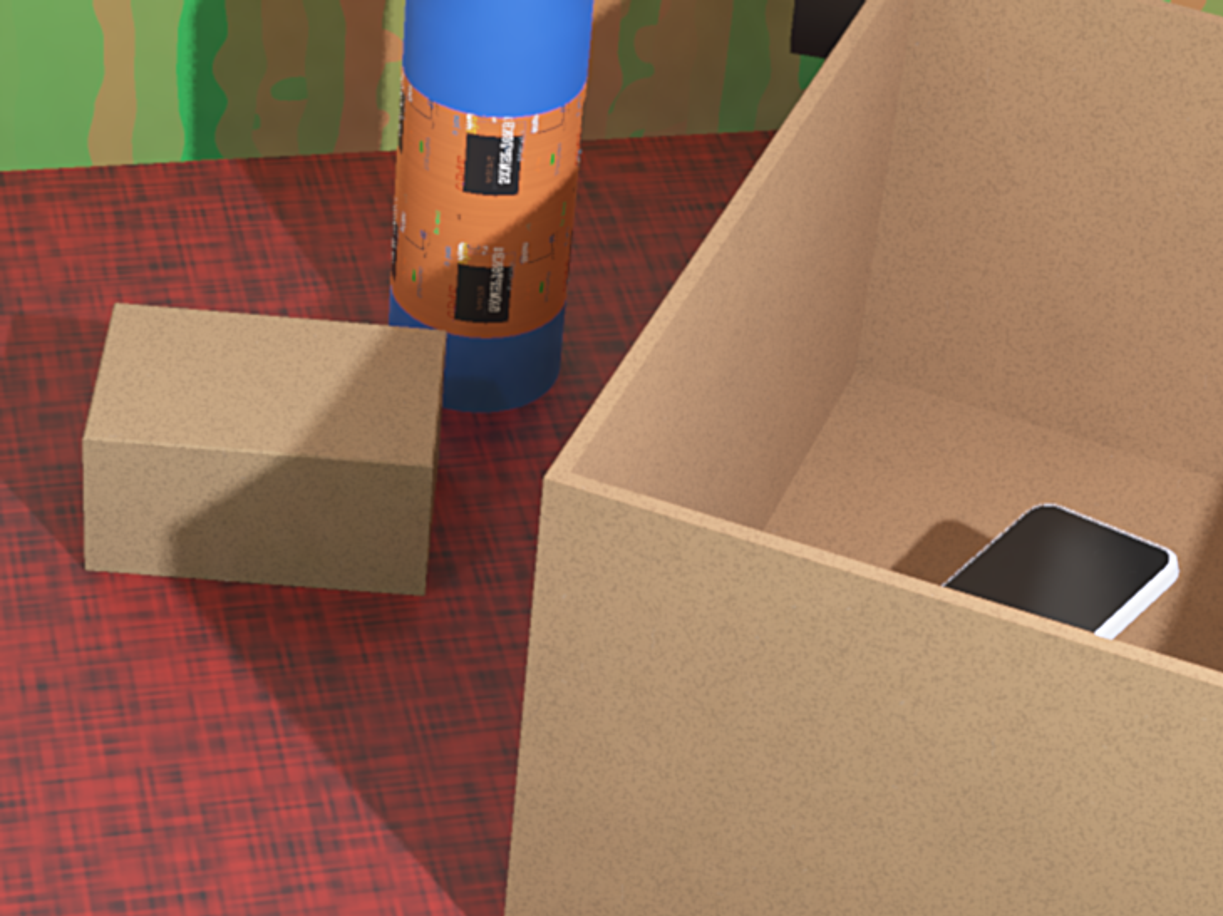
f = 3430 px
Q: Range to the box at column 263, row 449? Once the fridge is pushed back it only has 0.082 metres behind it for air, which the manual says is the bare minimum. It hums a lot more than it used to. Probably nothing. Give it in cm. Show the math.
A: Actual span: about 13.6 cm
Opposite edges: (84, 435), (436, 462)
Span in pixels = sqrt((436 - 84)^2 + (462 - 435)^2) = 353 px
Distance = focal length * actual span / span in pixels = 3430 * 13.6 / 353 = 132.1 cm
